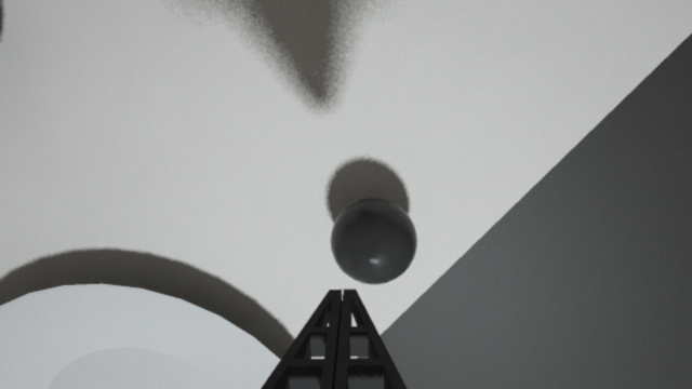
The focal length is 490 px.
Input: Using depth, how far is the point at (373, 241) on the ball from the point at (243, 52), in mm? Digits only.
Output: 111
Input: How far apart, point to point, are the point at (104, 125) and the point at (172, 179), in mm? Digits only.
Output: 44
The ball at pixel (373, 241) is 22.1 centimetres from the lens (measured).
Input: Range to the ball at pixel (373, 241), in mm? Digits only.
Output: 221
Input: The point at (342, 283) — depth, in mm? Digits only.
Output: 276
